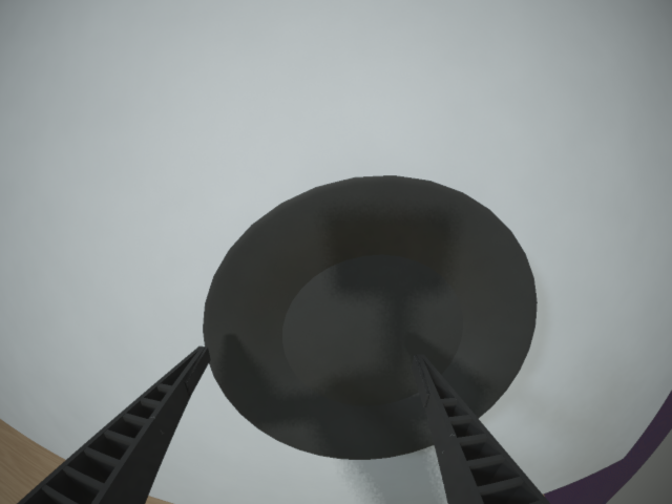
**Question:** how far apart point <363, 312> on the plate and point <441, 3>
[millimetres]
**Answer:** 157 mm

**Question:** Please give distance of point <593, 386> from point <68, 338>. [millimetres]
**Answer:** 428 mm

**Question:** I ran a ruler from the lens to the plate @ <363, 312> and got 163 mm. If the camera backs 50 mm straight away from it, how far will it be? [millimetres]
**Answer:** 213 mm

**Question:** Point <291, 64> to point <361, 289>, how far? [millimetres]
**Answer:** 118 mm

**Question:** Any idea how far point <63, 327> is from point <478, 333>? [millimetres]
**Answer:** 303 mm

